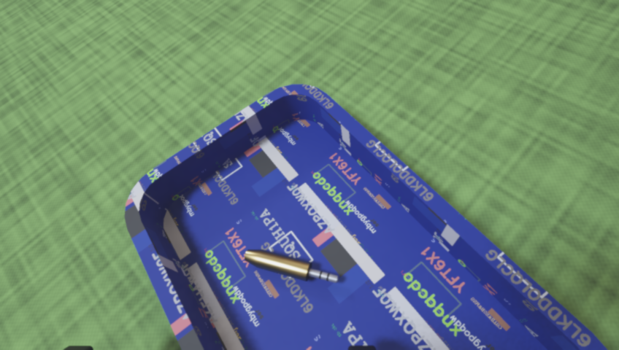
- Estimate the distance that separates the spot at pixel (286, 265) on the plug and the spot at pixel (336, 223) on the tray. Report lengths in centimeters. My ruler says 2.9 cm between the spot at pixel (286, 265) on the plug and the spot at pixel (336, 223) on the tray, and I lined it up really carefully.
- It comes to 2.9 cm.
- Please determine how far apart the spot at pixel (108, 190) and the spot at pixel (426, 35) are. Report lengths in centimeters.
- 19.7 cm
